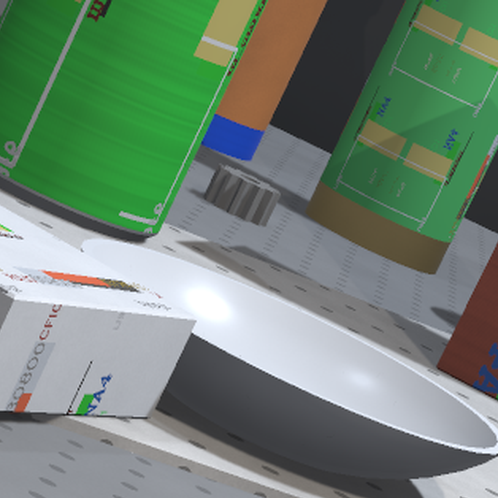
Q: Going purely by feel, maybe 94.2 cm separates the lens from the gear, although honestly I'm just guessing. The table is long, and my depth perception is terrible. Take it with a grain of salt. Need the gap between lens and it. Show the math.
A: Physical span ≈ 2.5 cm
Opposite edges: (212, 181), (272, 209)
Span in pixels = √((272 − 212)² + (209 − 181)²) = 66 px
Focal length ≈ 3000 px
Depth = focal length × physical span ÷ span in pixels = 3000 × 2.5 ÷ 66 = 113.6 cm
